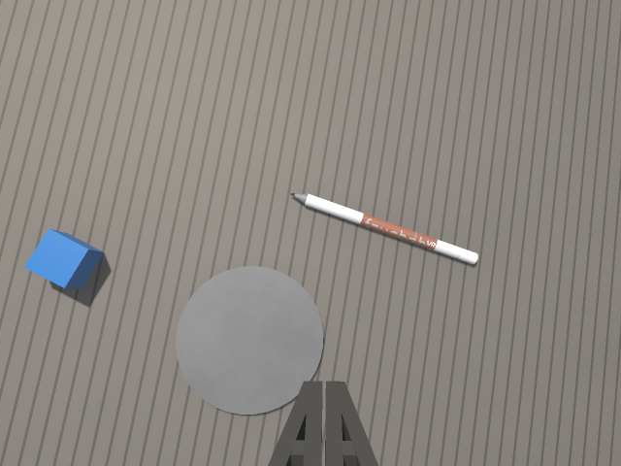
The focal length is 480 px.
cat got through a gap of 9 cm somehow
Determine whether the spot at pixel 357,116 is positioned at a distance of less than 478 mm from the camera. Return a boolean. true
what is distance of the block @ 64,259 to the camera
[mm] 269
